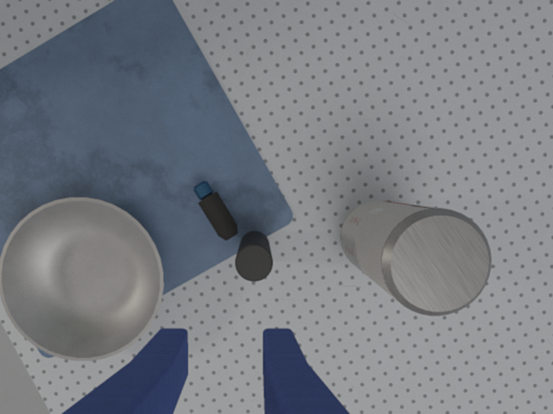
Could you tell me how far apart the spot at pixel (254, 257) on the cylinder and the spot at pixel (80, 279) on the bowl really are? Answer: 18 centimetres
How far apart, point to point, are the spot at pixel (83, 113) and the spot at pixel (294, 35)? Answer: 20.2 centimetres
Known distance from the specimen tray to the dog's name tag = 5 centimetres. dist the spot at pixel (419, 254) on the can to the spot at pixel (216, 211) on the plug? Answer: 16.7 centimetres
